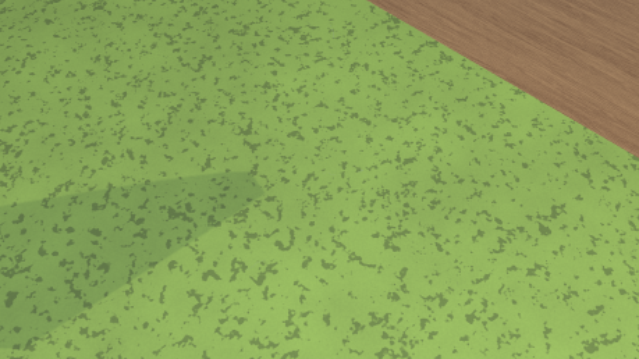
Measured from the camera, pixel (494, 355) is 8 in away.
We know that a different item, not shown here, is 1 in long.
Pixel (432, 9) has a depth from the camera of 57 in.
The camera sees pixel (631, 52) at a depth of 53 in.
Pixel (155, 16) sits 12 in from the camera.
